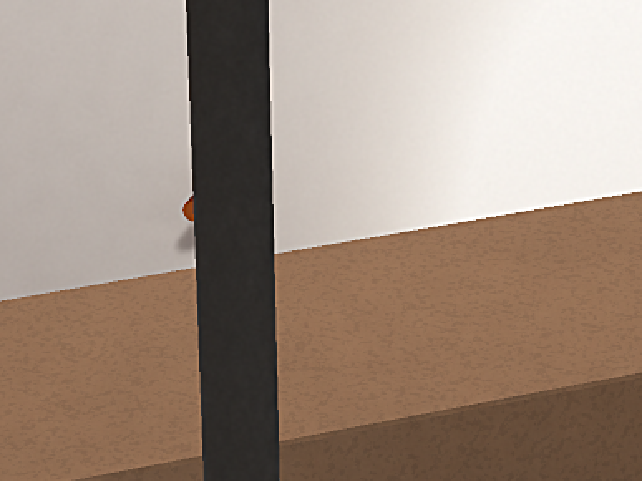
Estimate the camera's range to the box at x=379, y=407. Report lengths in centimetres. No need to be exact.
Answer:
64
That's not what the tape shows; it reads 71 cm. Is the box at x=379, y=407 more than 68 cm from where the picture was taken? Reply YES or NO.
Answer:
YES
